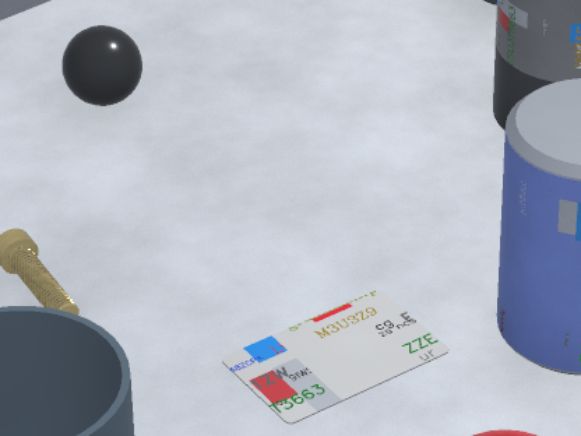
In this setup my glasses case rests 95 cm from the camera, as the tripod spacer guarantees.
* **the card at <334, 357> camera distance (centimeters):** 111.2
